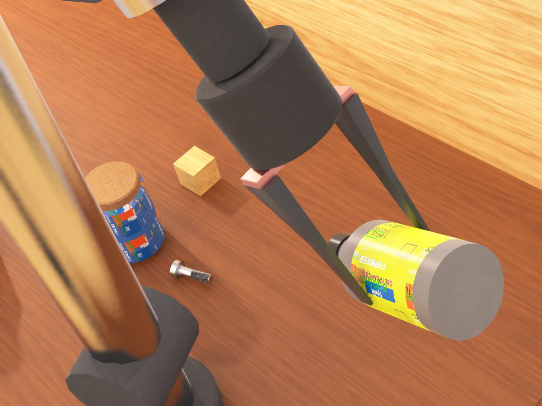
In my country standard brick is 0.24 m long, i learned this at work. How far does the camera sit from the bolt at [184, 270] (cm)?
107.1
